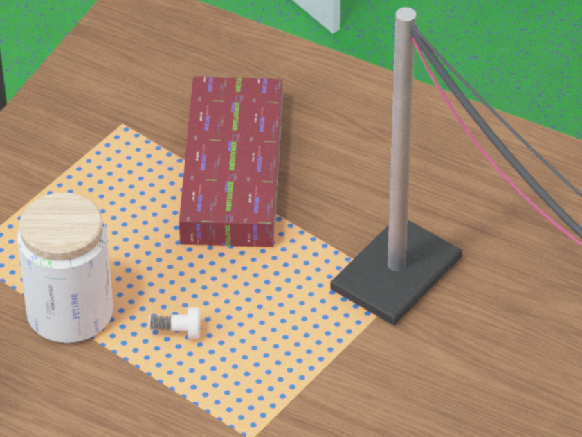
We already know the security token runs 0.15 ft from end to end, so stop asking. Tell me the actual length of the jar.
roughly 0.5 ft

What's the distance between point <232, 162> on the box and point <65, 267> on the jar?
roughly 0.9 ft

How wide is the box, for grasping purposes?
roughly 0.3 ft

